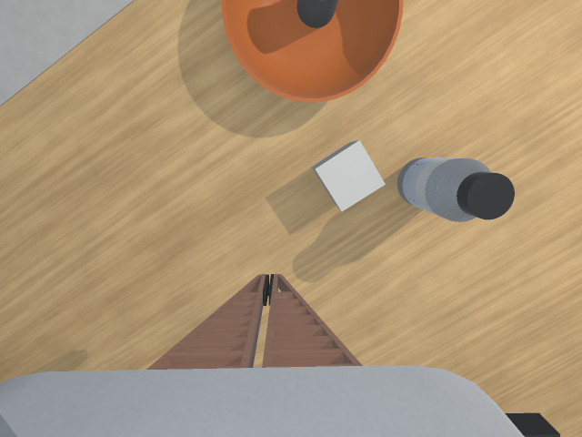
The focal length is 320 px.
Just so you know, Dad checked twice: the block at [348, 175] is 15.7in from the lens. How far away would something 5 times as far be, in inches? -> 78.5
